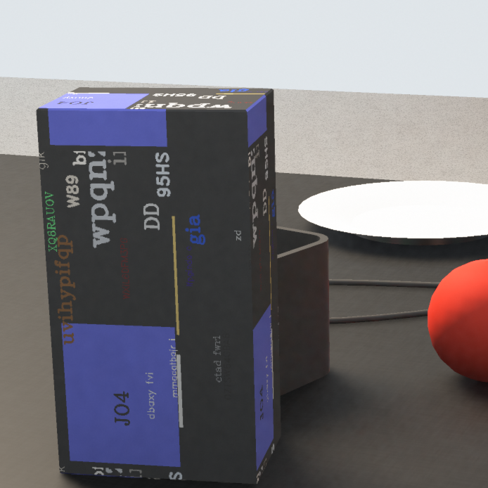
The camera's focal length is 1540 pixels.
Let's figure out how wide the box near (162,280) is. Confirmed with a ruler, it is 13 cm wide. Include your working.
Real size: about 13.0 cm (your figure)
There's nothing to calculate: the width is 13.0 cm.
